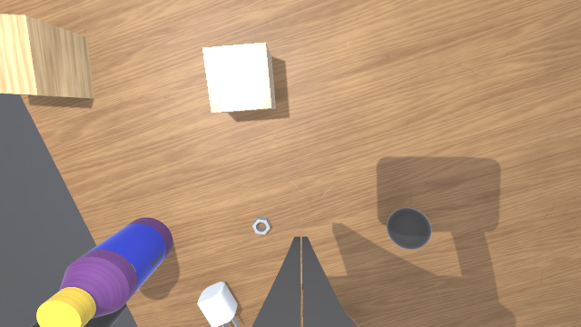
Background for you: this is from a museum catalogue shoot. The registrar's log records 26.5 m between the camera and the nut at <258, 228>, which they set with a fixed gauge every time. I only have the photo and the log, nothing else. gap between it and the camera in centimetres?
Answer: I think there's been a mix-up: it looks like 26.5 cm, not 26.5 m.
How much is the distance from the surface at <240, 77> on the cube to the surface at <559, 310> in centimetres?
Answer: about 42.4 cm
